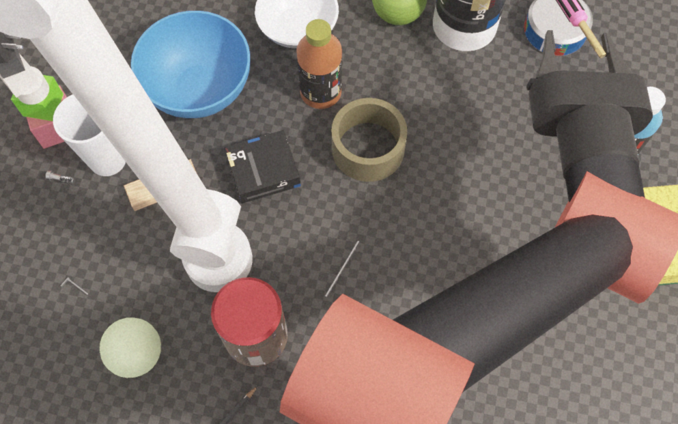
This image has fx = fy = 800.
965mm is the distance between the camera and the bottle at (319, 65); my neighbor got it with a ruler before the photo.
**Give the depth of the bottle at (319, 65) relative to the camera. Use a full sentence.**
The scene depth at the bottle at (319, 65) is 965mm.

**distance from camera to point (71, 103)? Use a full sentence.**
In camera coordinates, point (71, 103) has a depth of 943mm.

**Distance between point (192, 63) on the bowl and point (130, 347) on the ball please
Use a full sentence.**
Point (192, 63) on the bowl and point (130, 347) on the ball are 406mm apart.

